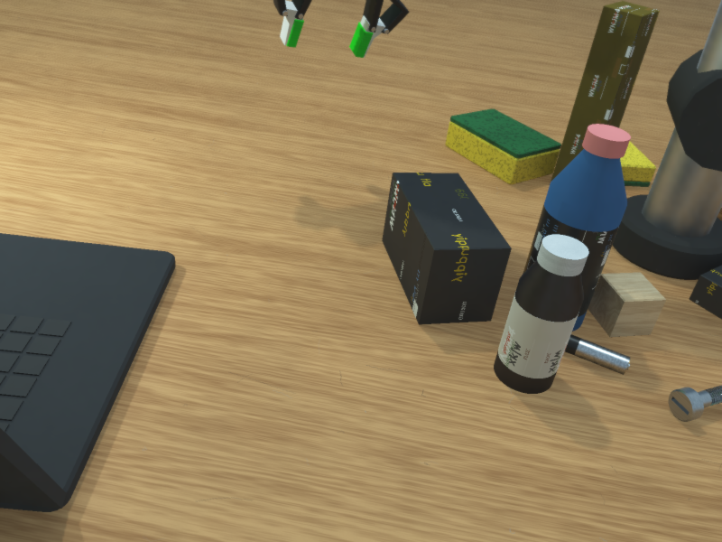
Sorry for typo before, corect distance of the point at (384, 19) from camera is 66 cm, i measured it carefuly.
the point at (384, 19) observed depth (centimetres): 66
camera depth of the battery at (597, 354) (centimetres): 51
